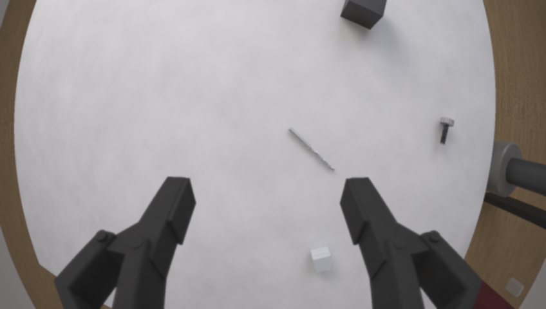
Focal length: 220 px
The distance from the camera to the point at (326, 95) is 224mm.
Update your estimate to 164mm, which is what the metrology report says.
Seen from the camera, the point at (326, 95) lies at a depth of 164mm.
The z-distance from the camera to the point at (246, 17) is 157mm.
